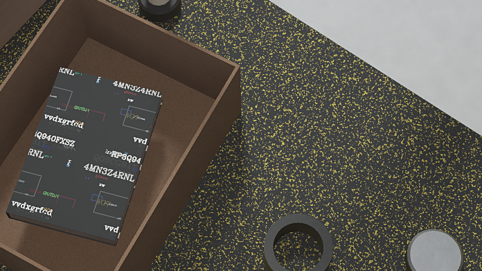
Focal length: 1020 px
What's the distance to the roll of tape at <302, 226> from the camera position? 1.57 m
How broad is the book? 0.17 m
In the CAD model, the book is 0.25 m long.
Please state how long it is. 0.25 m
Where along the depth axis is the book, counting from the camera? 1.56 m
